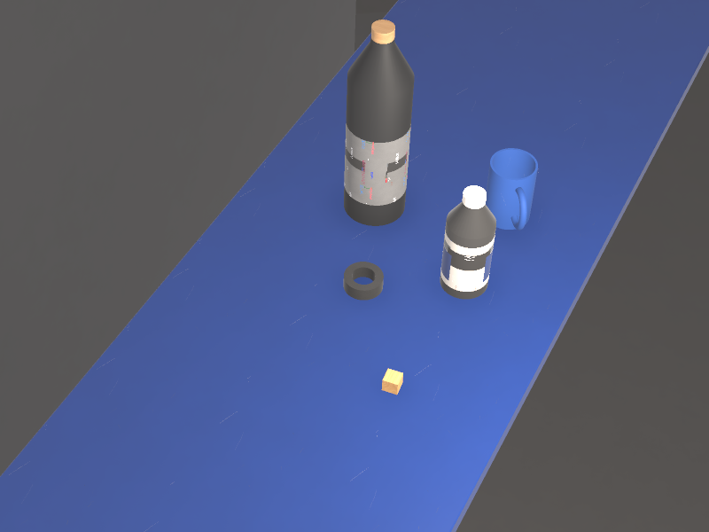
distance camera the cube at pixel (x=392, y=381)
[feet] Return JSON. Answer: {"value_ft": 5.5}
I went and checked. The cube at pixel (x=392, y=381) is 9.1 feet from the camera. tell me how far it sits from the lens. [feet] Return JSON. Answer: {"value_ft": 9.1}
